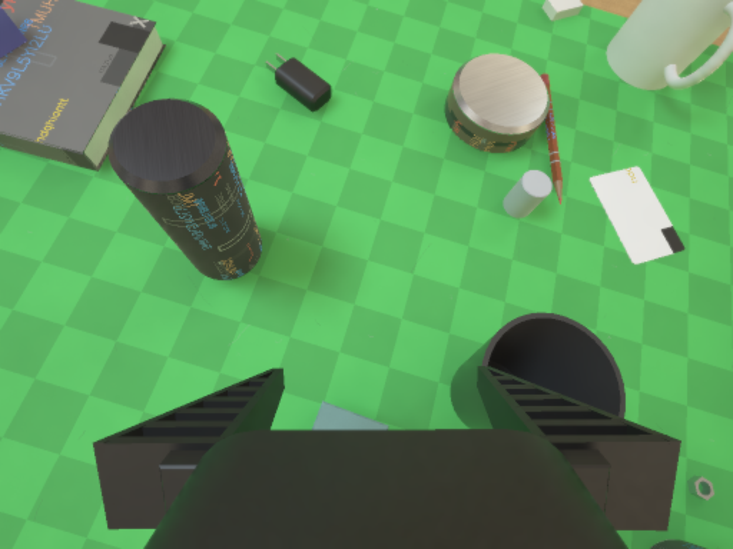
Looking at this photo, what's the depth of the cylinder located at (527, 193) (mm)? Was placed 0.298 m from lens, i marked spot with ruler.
298 millimeters.
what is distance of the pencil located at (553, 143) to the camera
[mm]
Approx. 346 millimeters.
